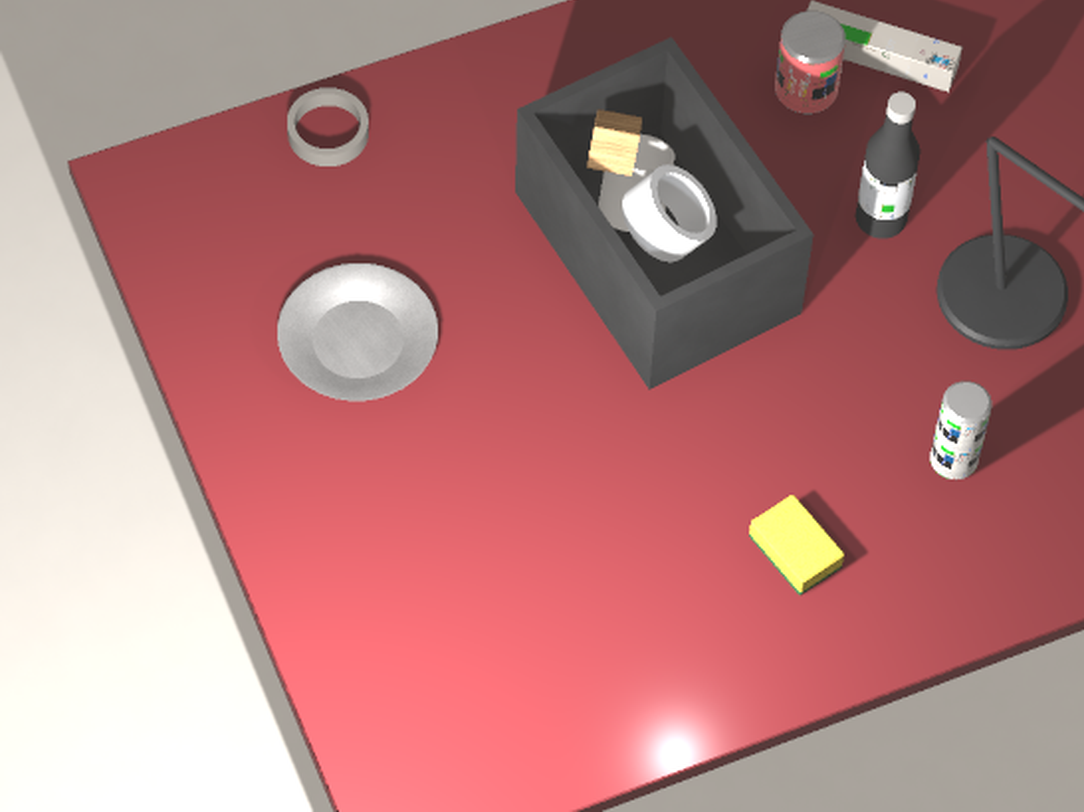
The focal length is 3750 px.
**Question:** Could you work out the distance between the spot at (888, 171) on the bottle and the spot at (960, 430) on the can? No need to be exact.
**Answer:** 1 ft

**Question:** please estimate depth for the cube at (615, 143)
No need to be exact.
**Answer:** 14 ft

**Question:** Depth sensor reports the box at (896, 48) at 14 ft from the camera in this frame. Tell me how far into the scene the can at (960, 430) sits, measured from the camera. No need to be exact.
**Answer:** 13 ft

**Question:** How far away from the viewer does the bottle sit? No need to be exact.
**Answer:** 13 ft

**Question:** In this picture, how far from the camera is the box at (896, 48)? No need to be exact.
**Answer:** 14 ft

